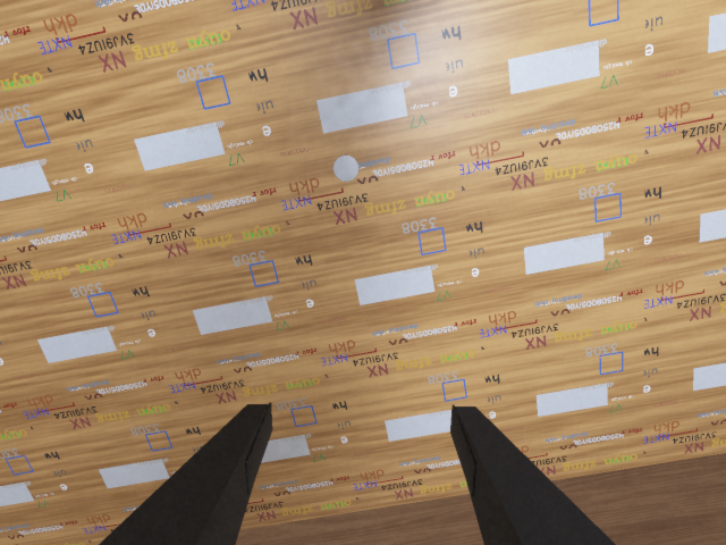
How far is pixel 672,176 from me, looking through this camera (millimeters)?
Close to 394 millimeters.
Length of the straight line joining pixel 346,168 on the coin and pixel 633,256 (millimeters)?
Estimated: 308 millimeters.
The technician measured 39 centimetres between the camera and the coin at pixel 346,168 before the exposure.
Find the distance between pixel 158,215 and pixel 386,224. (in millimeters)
229 millimeters
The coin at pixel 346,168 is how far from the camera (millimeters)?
Based on your figure, 390 millimeters.
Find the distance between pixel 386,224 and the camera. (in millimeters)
That's 408 millimeters.
